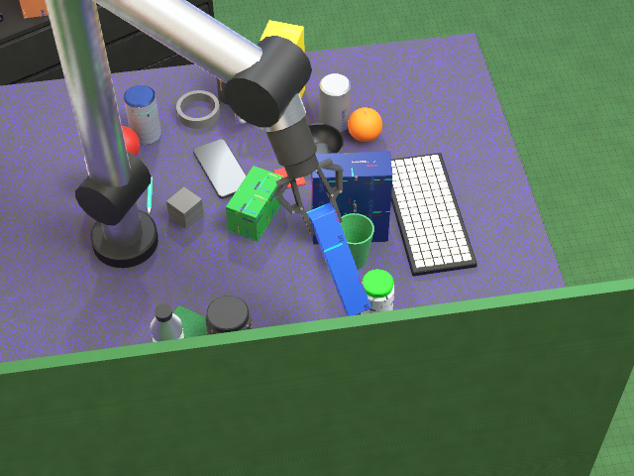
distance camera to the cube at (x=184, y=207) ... 2.3 m
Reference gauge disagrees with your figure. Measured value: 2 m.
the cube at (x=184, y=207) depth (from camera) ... 2 m
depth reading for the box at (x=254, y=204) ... 1.97 m
